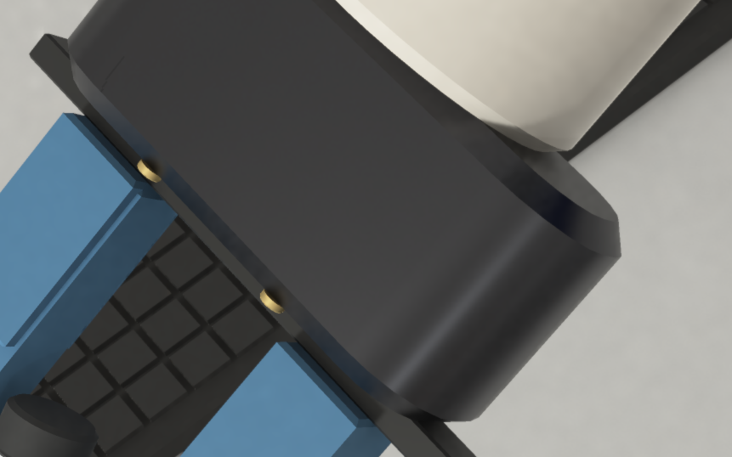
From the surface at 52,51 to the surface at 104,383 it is 33.5 centimetres.
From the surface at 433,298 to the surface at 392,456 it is 36.2 centimetres.
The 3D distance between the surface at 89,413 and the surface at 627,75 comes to 39.6 centimetres.
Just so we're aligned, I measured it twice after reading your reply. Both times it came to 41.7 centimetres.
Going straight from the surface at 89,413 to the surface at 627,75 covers 41.7 centimetres.
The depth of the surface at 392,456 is 70.4 centimetres.
